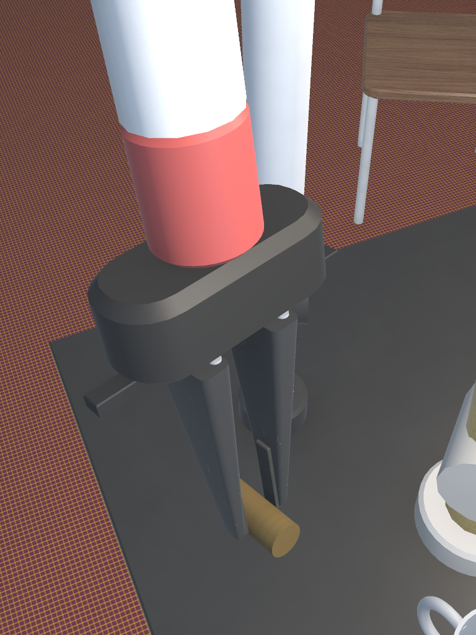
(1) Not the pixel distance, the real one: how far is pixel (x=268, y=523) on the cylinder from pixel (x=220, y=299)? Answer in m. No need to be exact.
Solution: 0.14
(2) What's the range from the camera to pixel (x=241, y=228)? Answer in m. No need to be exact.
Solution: 0.27
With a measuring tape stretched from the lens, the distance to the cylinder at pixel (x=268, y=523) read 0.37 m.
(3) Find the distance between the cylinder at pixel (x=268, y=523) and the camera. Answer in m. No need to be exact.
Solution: 0.37
